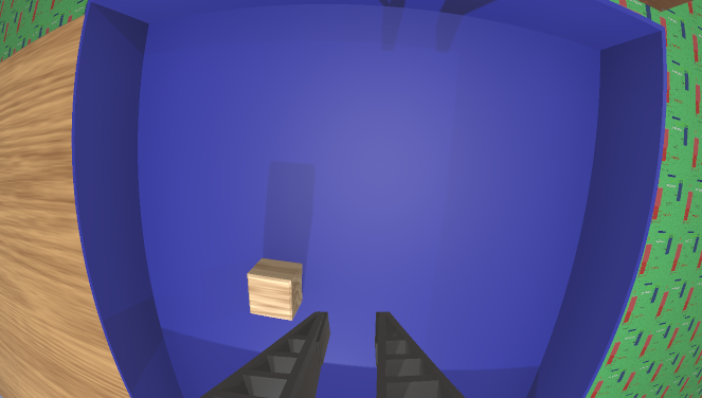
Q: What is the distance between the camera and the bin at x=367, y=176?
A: 150 millimetres
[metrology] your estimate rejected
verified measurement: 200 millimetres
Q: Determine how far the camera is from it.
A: 200 millimetres
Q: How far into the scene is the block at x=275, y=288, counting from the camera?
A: 190 millimetres
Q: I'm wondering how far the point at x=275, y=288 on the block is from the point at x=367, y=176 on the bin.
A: 90 millimetres
